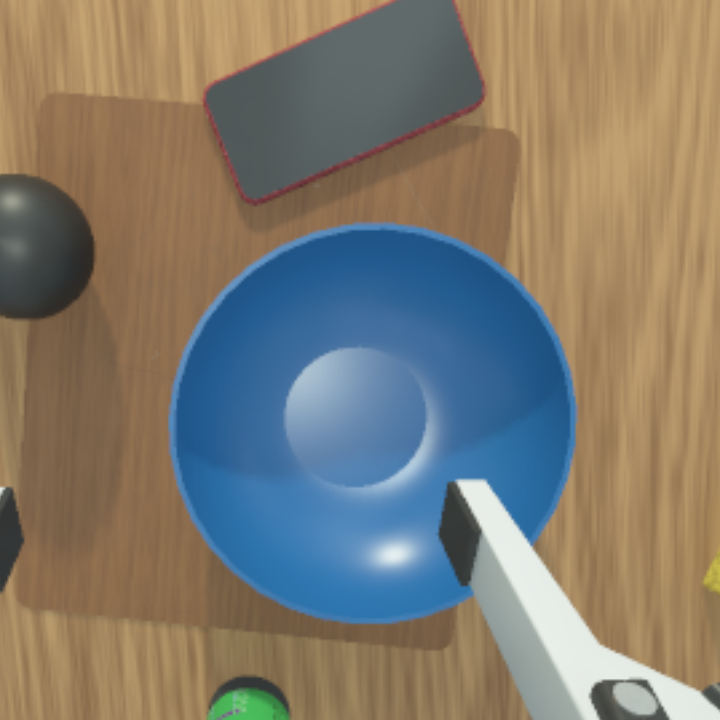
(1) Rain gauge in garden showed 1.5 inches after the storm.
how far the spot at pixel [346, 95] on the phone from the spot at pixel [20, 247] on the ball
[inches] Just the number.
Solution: 7.5
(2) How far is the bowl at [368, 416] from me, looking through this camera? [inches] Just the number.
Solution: 14.7
